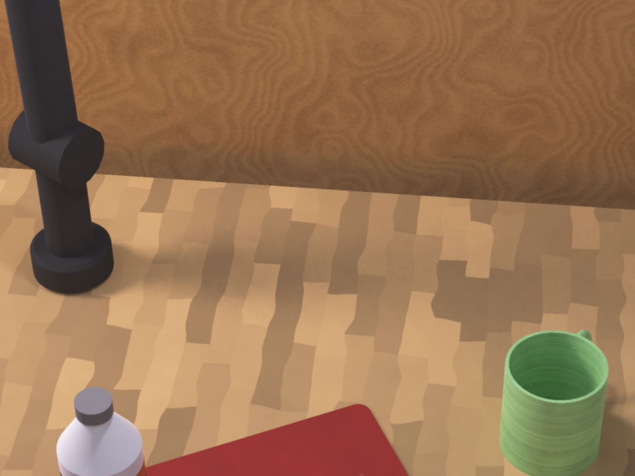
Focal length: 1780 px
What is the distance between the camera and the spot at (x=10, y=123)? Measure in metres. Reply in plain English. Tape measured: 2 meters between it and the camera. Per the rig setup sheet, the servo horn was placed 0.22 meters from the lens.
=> The camera is 2 meters from the spot at (x=10, y=123).
